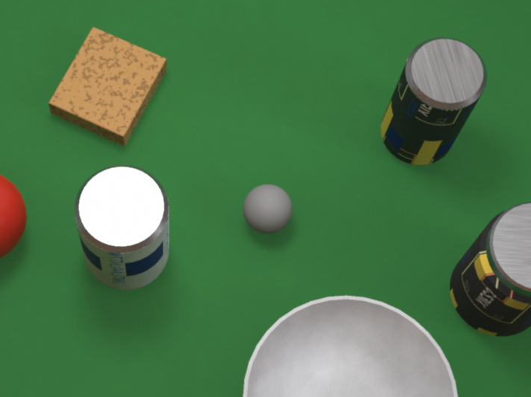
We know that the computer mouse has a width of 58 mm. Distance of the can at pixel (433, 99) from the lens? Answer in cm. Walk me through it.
True size ≈ 6.4 cm
Opposite edges: (397, 83), (467, 118)
Size in pixels = √((467 - 397)² + (118 - 83)²) = 78 px
Focal length ≈ 1130 px
Depth = focal length · true size / size in pixels = 1130 · 6.4 / 78 = 92.7 cm
